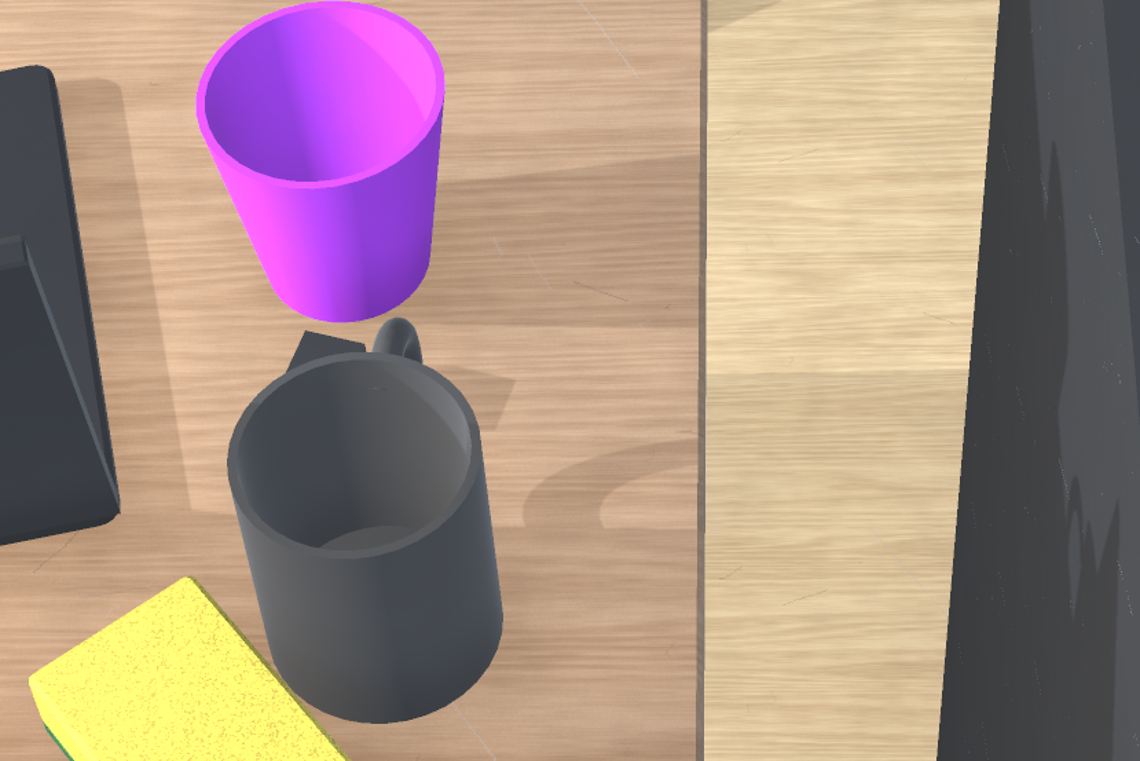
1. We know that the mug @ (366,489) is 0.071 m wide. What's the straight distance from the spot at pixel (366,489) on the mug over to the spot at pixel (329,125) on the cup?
Approximately 0.144 m.
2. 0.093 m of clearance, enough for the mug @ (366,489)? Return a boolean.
True
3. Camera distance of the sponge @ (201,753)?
Approximately 0.936 m.
